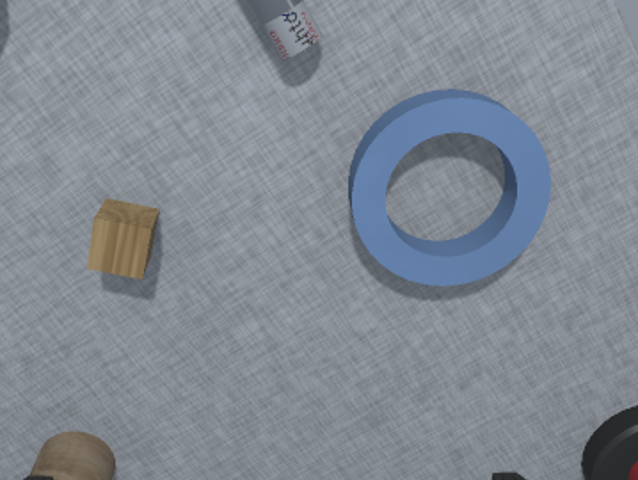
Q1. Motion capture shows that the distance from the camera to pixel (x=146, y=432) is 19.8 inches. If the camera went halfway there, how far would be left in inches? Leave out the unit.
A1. 9.9

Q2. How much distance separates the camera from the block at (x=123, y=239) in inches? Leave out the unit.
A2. 16.2

